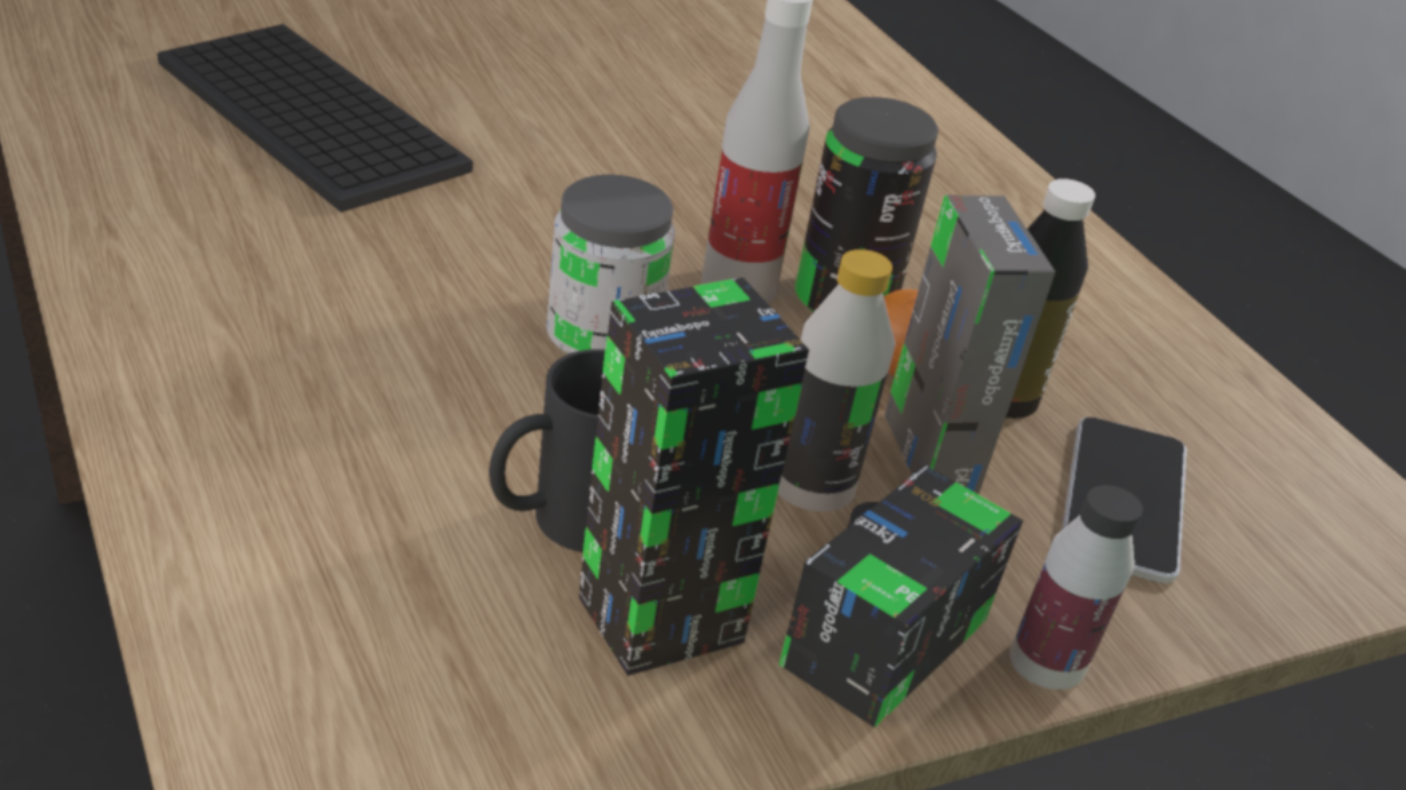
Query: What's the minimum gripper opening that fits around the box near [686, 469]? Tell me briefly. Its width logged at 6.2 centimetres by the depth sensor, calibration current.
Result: 6.2 centimetres, going by the figure you gave.
